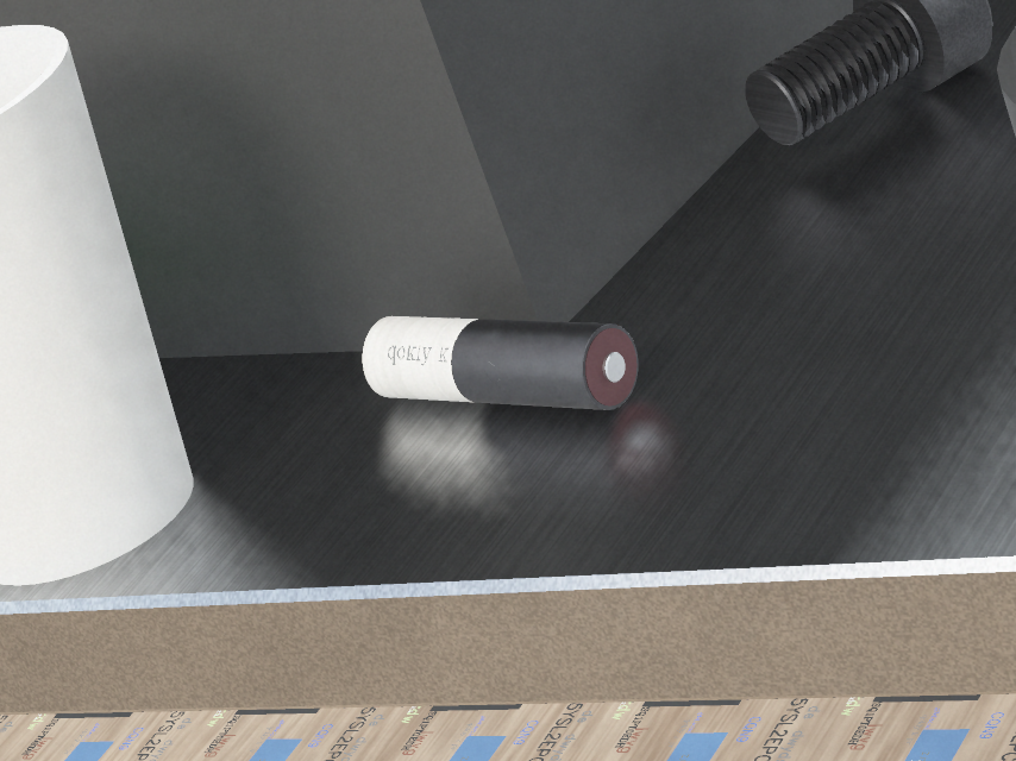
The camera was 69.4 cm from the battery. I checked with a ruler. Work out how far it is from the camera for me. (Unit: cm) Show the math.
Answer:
Distance from the camera = 69.4 cm (from the question)
Answer: 69.4 cm
